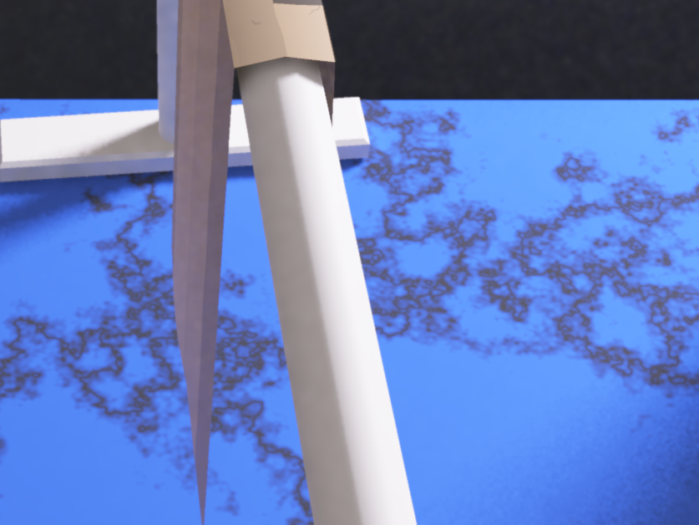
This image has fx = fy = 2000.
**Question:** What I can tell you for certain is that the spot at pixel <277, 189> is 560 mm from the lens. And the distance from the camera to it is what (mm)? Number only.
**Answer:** 560

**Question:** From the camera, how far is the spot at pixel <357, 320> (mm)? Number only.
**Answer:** 527

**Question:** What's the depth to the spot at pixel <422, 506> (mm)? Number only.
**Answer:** 910

